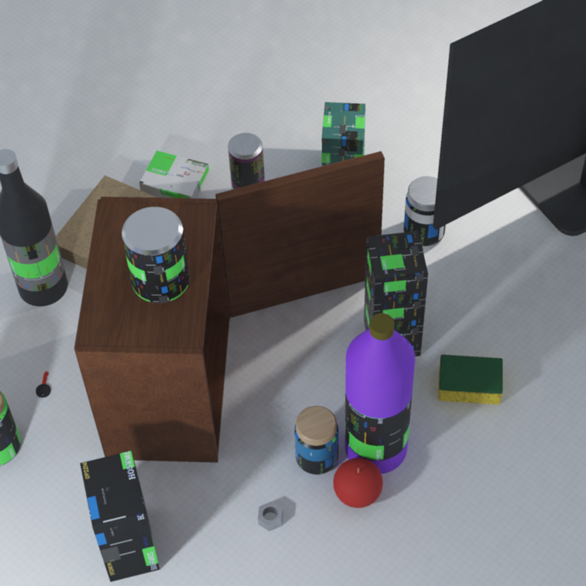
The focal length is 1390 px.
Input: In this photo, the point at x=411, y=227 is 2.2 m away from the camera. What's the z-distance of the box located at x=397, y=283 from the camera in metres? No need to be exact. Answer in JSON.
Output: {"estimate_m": 1.9}
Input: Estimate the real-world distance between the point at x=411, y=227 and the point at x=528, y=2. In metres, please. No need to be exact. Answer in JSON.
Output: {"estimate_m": 0.6}
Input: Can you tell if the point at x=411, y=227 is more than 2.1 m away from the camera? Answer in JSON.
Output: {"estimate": true}
